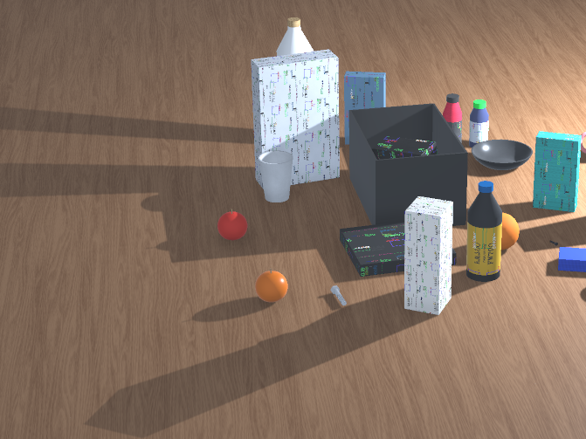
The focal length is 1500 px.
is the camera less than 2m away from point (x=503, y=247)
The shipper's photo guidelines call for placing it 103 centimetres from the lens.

no

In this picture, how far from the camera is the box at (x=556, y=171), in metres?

3.26m

